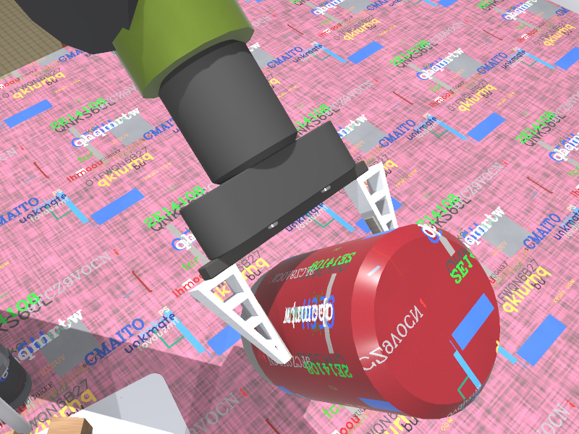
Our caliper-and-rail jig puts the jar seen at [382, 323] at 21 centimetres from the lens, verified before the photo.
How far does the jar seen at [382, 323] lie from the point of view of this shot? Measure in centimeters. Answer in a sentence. No need to estimate: it's 21 centimetres.
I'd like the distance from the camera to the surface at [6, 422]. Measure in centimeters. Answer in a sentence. That's 51.1 centimetres.
